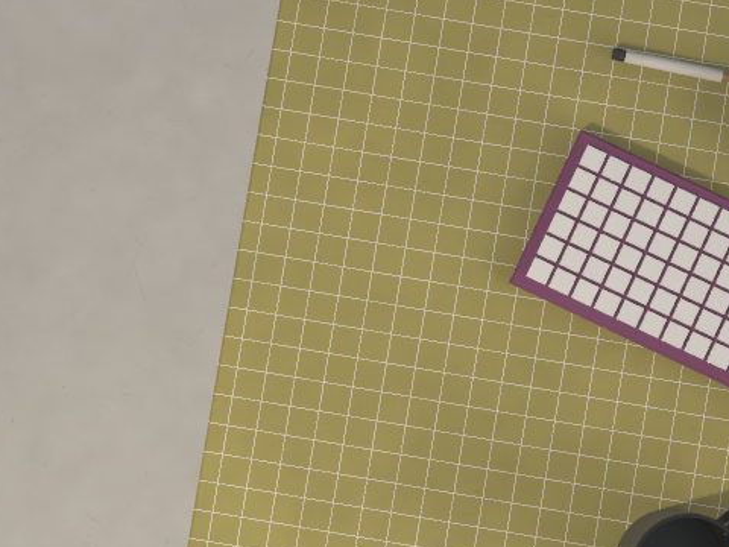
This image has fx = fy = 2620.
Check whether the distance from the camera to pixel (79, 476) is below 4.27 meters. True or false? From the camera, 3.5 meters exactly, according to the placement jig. True
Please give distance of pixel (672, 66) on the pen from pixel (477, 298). It comes to 0.31 meters.
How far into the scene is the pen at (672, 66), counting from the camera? The depth is 2.67 meters.
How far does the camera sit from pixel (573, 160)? 2.66 meters.
